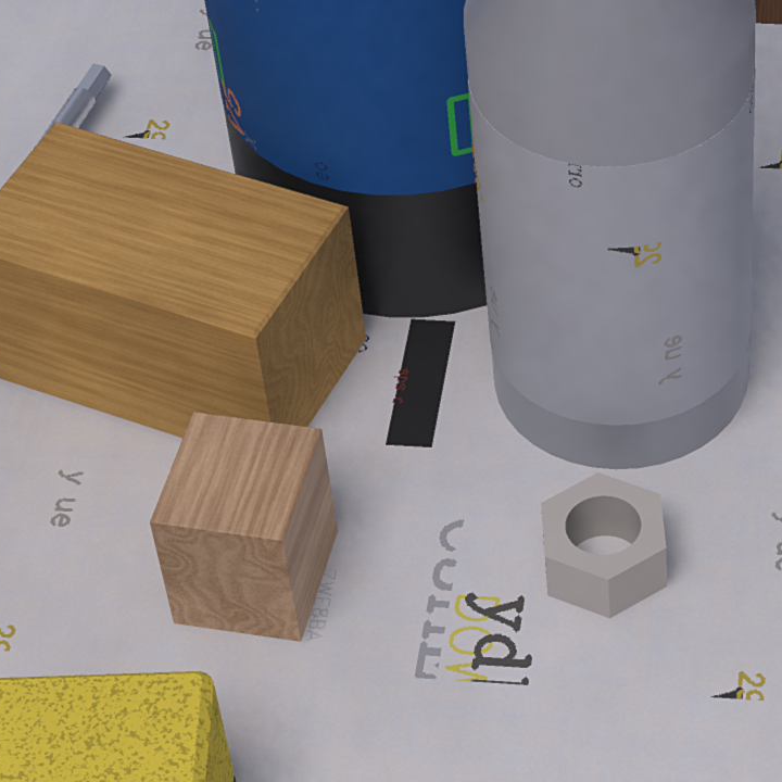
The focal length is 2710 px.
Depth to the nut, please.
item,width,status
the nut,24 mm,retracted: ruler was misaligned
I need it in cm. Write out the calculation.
True size ≈ 2.6 cm
Endpoints: (544, 549), (665, 540)
Size in pixels = √((665 − 544)² + (549 − 540)²) = 121 px
Depth = focal length × true size ÷ size in pixels = 2710 × 2.6 ÷ 121 = 58.2 cm
